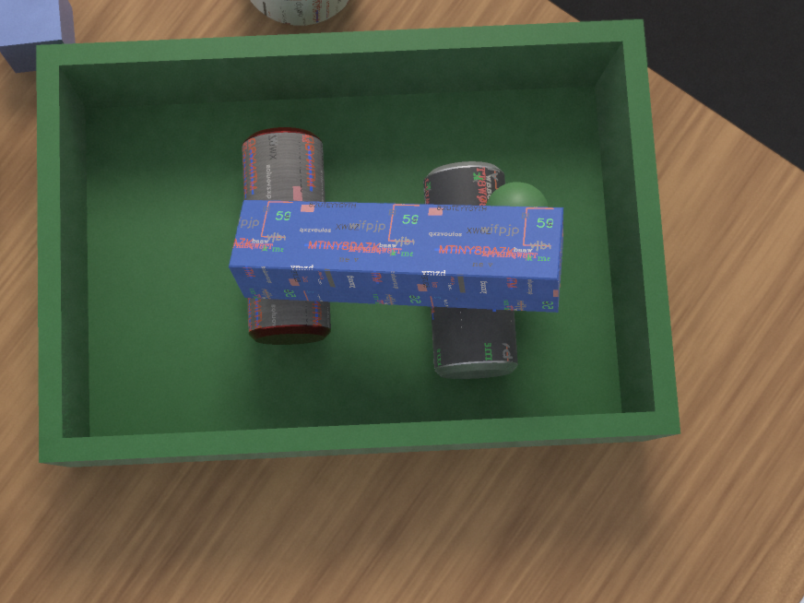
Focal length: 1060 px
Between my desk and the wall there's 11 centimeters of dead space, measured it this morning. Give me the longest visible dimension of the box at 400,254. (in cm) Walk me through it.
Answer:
Distance ≈ 60.2 cm
Endpoints: (233, 245), (560, 260)
Span in pixels = √((560 − 233)² + (260 − 245)²) = 327 px
Actual span = distance × span in pixels / focal length = 60.2 × 327 / 1060 = 18.6 cm
